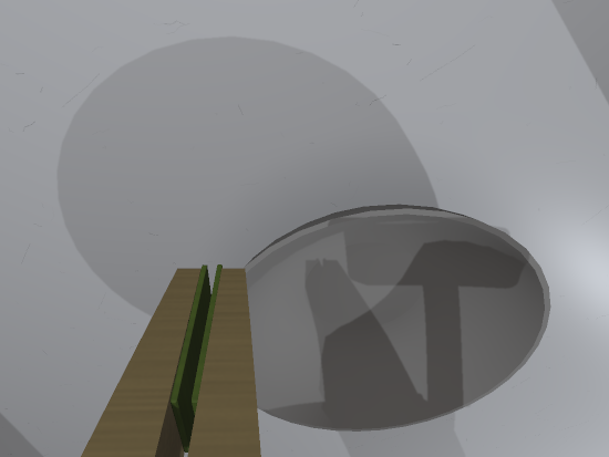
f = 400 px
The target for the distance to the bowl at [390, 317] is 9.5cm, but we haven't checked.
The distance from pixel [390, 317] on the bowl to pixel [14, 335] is 27.2cm.
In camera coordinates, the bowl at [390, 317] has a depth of 28.7cm.
